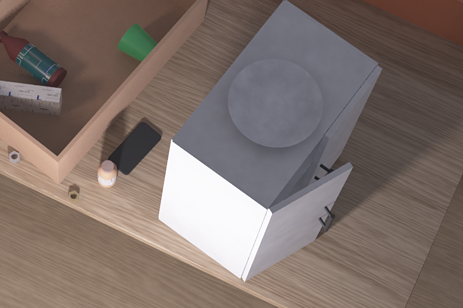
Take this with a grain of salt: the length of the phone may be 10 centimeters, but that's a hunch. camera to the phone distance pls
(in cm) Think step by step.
True size ≈ 14.0 cm
Edge pixels: (116, 167), (152, 128)
Size in pixels = √((152 − 116)² + (167 − 128)²) = 53 px
Focal length ≈ 1480 px
Depth = focal length × true size ÷ size in pixels = 1480 × 14.0 ÷ 53 = 390.9 cm
